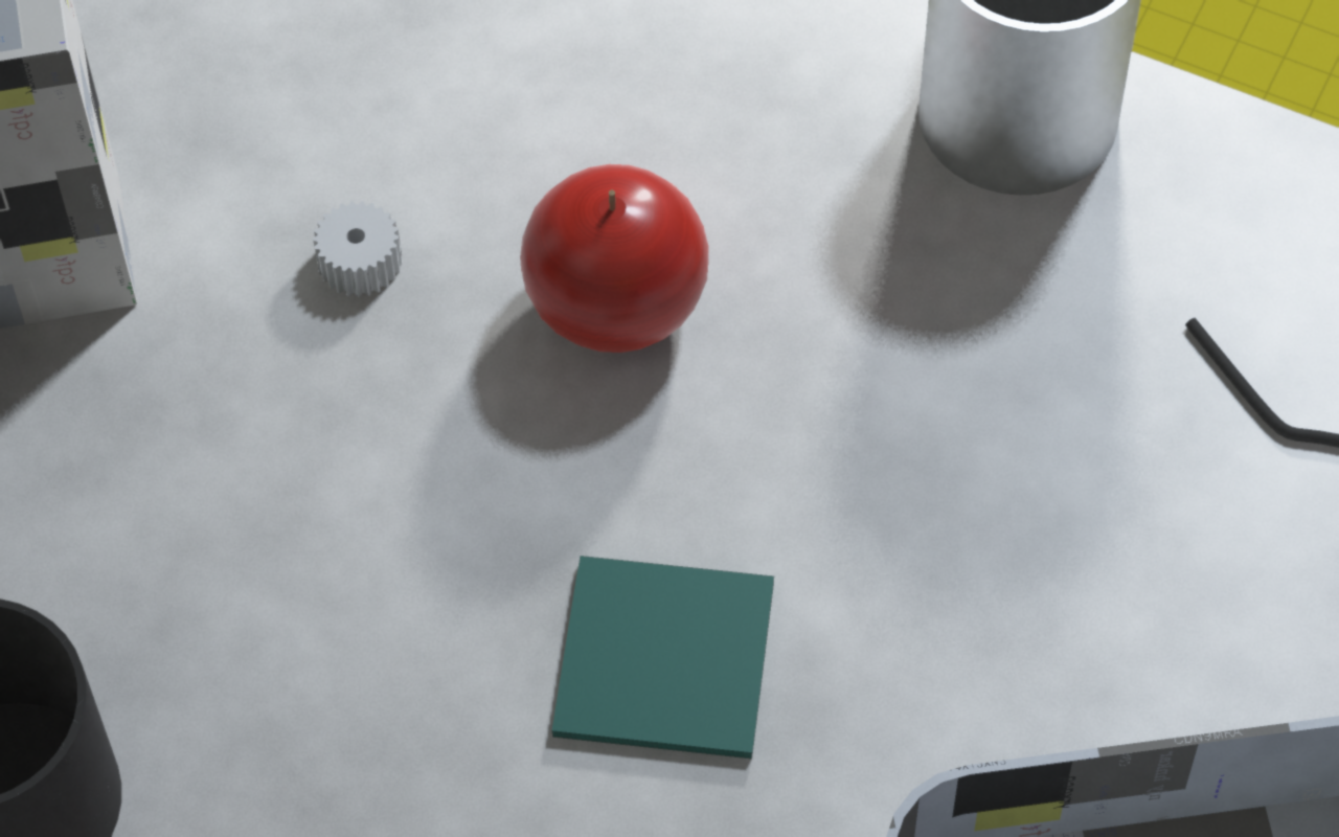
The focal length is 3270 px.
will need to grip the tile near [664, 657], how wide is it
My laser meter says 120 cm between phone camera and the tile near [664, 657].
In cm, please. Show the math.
Depth ≈ 120.0 cm (your figure)
Endpoints: (565, 645), (763, 667)
Apparent size = √((763 − 565)² + (667 − 645)²) = 199 px
True size = depth × apparent size / focal length = 120.0 × 199 / 3270 = 7.3 cm
